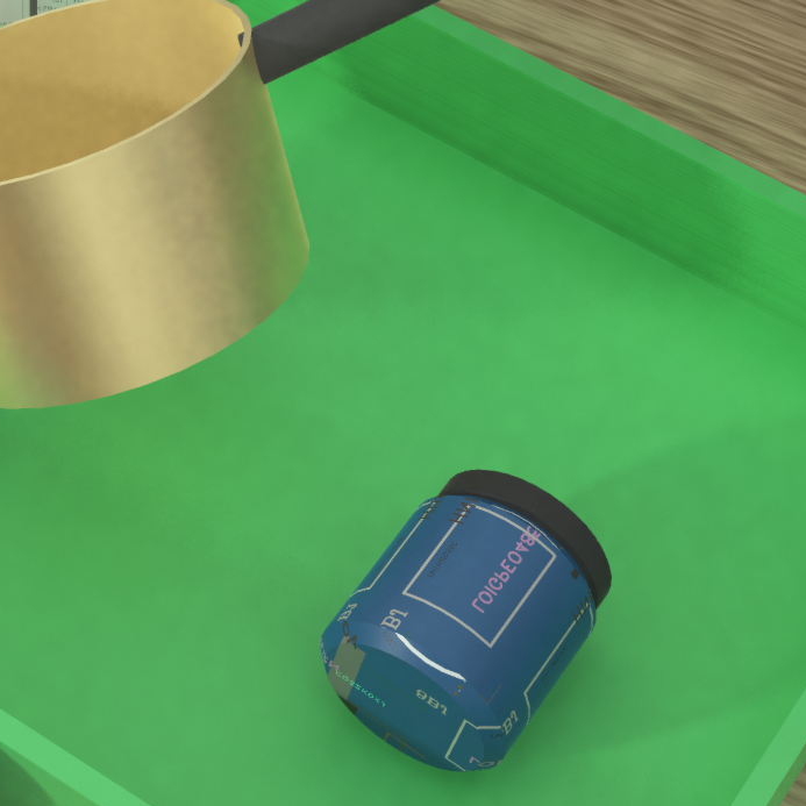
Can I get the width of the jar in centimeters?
8.3 cm

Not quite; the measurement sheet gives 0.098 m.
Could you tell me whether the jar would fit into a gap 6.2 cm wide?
no

